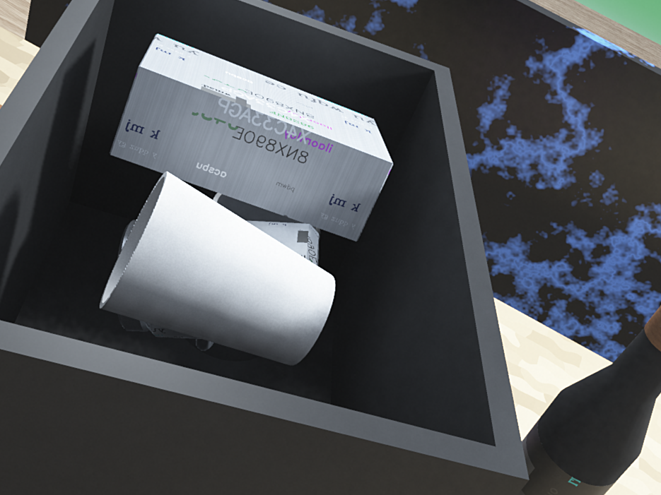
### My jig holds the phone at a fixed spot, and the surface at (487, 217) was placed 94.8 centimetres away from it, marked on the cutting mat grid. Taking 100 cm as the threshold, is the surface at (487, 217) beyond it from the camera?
no

